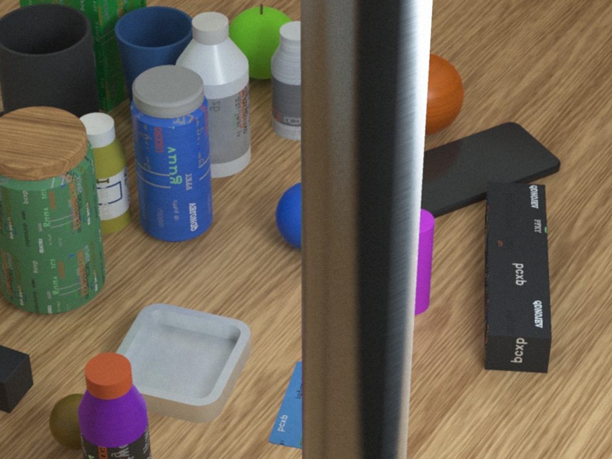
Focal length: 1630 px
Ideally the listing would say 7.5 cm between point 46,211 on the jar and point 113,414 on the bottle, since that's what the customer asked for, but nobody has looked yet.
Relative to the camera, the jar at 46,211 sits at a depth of 120.3 cm.
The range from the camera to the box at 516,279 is 125 cm.
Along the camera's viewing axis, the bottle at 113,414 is 105.6 cm out.
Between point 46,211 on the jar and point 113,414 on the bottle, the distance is 20.9 cm.
